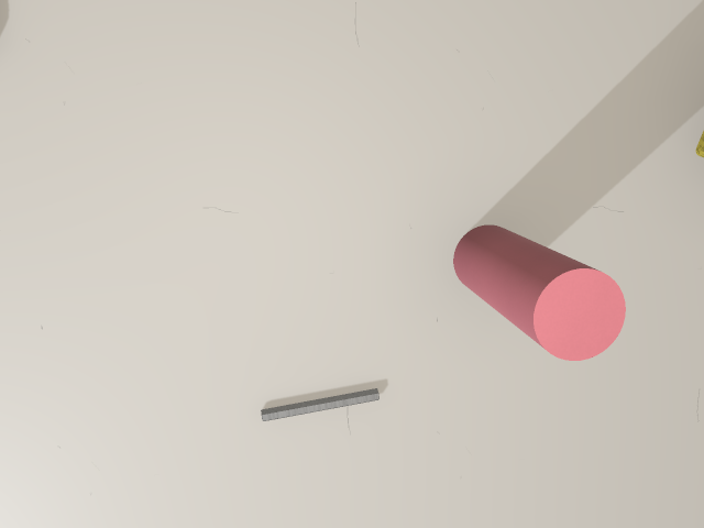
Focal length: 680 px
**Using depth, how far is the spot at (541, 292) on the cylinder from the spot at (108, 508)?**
21.8 cm.

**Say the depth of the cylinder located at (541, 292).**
21.5 cm.

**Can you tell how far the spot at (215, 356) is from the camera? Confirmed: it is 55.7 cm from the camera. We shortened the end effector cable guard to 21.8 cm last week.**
55.7 cm.

